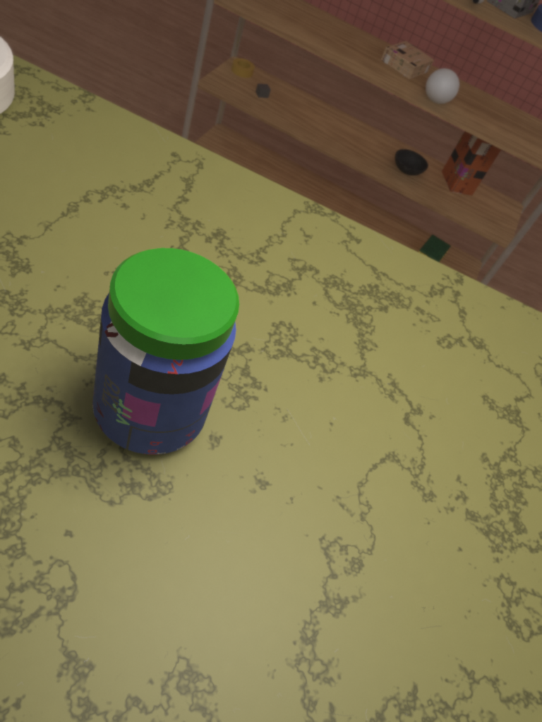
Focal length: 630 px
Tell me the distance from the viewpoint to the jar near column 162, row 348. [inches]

Approximately 10.6 inches

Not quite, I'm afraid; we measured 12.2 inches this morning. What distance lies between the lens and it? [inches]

12.2 inches

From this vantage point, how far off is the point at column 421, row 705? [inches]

Approximately 13.6 inches

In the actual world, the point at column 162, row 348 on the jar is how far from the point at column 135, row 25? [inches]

Approximately 112.7 inches

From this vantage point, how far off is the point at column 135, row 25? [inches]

Approximately 107.3 inches

